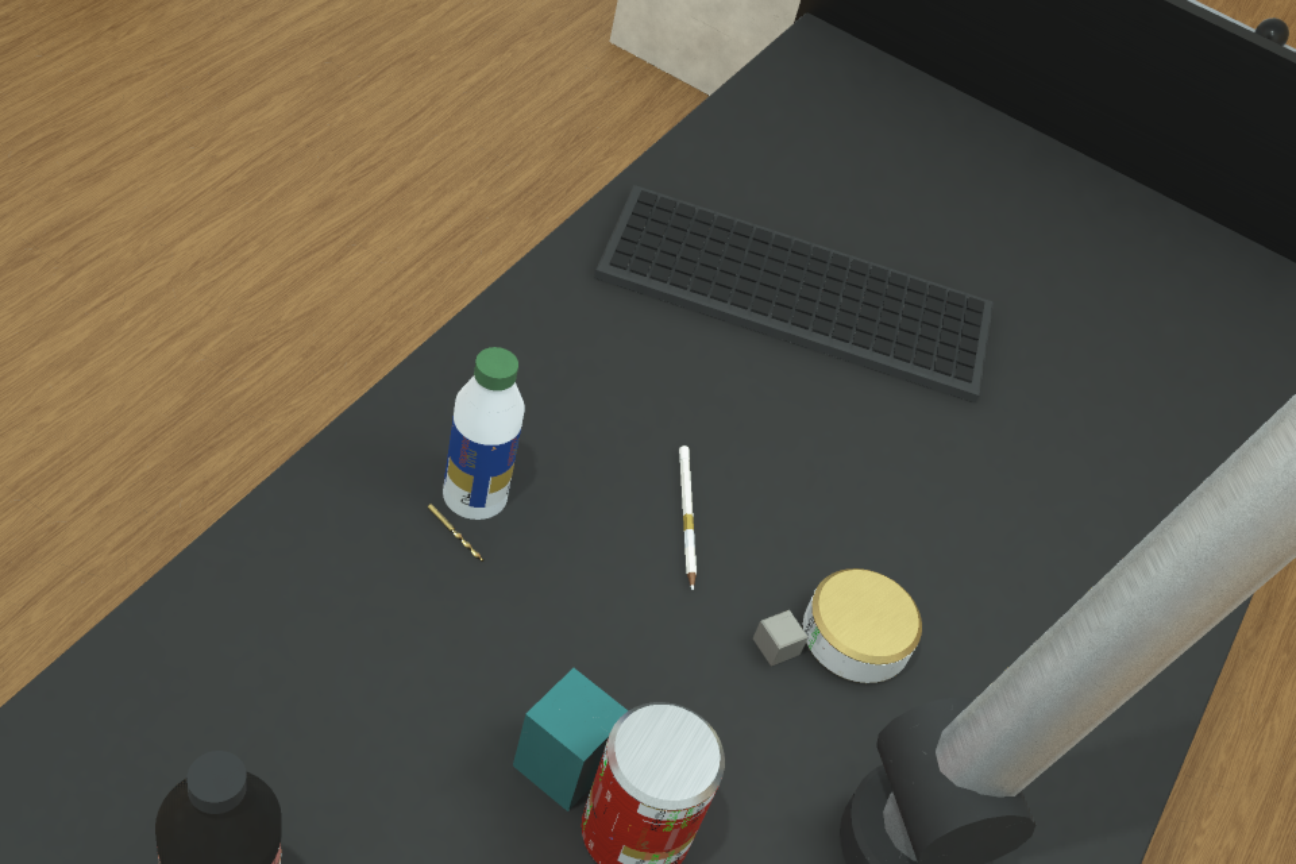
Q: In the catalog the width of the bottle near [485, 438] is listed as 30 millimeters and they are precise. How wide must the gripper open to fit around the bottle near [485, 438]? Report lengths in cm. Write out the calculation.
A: Real size ~ 3.0 cm (from the question)
No estimate is needed, so the answer is 3.0 cm.
